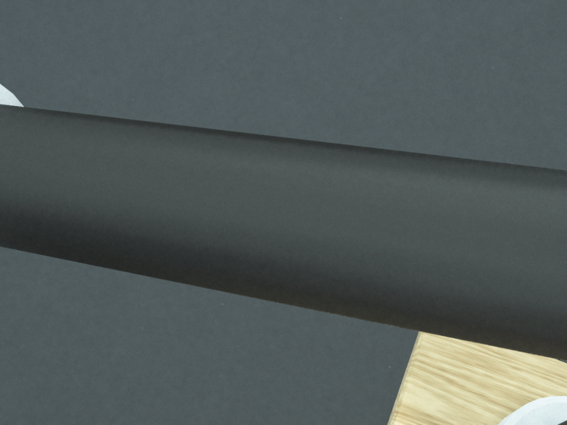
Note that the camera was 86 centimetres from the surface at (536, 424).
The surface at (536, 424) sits 86 centimetres from the camera.
